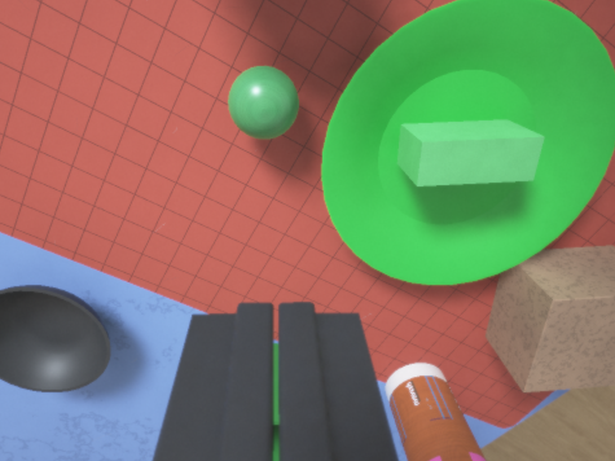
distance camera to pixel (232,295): 0.346 meters.
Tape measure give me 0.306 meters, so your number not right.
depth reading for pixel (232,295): 0.306 meters.
